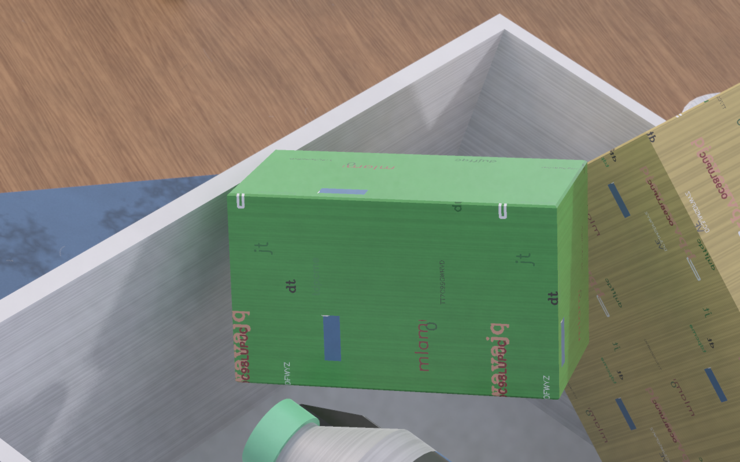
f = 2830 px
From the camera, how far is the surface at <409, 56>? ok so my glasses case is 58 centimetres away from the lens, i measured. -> The surface at <409, 56> sits about 278.1 centimetres away.
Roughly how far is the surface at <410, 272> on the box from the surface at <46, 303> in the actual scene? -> The distance is about 13.8 centimetres.
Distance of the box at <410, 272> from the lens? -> It's 106.3 centimetres away.
